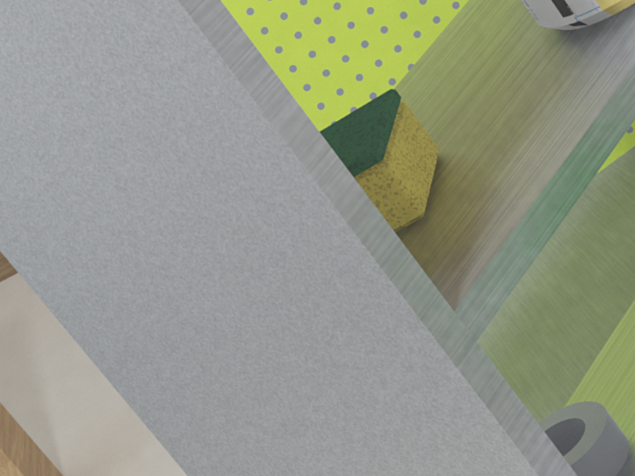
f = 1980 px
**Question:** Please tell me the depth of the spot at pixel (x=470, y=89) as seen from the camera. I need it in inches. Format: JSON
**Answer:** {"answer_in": 34.2}

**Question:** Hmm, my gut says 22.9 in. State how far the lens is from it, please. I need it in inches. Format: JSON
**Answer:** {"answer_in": 34.2}

